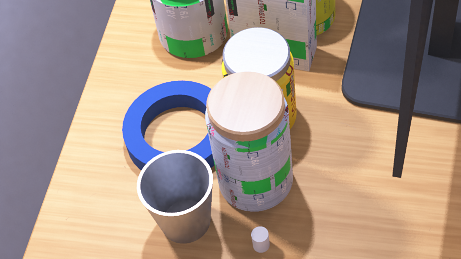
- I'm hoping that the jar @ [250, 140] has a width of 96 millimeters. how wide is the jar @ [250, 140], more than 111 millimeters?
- Nope
